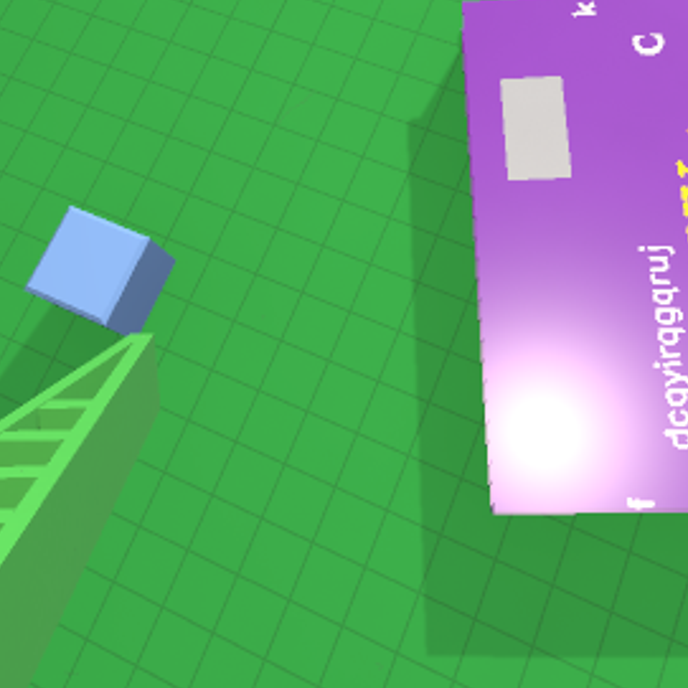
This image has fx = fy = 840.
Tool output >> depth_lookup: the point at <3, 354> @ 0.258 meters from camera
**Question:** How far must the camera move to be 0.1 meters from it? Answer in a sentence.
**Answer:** That would be 0.158 meters.

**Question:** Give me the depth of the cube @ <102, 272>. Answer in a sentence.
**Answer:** The depth is 0.23 meters.

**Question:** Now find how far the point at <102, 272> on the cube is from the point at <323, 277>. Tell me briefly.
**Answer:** Straight line: 0.063 meters.

